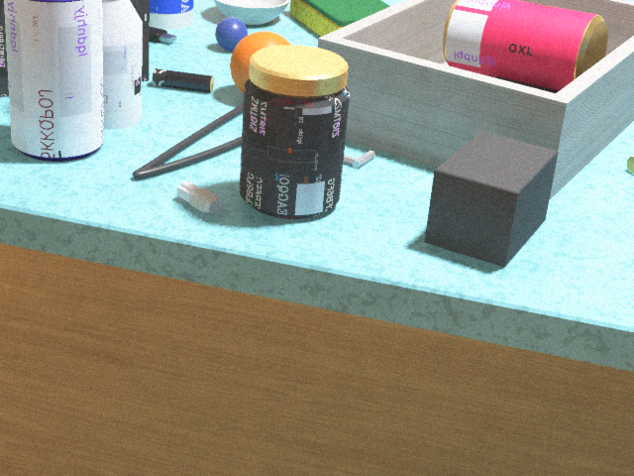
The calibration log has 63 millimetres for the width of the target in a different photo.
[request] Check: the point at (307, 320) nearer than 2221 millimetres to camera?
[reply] Yep.
